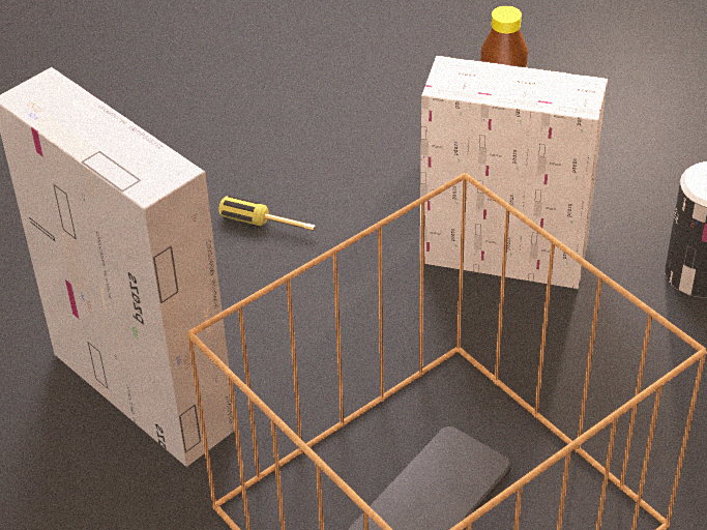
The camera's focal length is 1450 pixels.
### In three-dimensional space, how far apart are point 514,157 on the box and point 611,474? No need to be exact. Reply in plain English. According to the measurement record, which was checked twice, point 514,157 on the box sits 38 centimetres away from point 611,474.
The straight-line distance between point 514,157 on the box and point 611,474 is 38 centimetres.

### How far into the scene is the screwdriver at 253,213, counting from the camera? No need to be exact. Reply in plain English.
The screwdriver at 253,213 sits 189 centimetres from the camera.

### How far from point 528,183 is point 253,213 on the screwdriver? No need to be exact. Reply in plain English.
The direct distance between point 253,213 on the screwdriver and point 528,183 works out to 38 centimetres.

